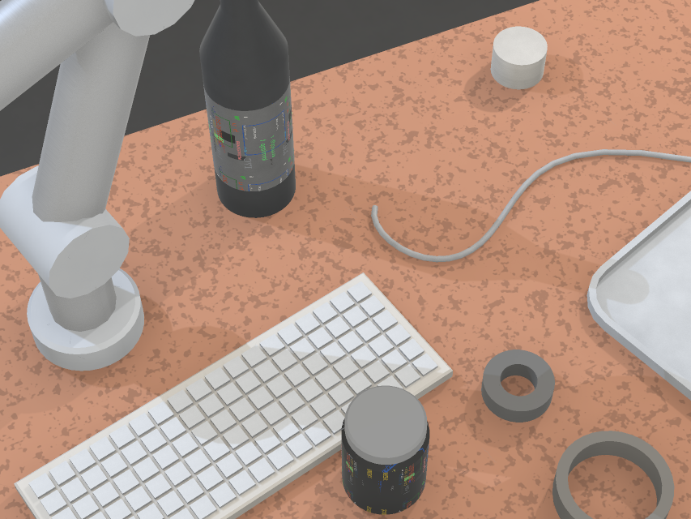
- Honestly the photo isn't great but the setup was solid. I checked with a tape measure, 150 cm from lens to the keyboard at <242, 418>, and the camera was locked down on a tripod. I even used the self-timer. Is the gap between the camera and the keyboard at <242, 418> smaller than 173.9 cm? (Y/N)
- Y
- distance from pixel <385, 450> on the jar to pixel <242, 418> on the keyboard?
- 20.9 cm
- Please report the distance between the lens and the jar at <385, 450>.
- 135.5 cm
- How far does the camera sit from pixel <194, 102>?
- 307.3 cm
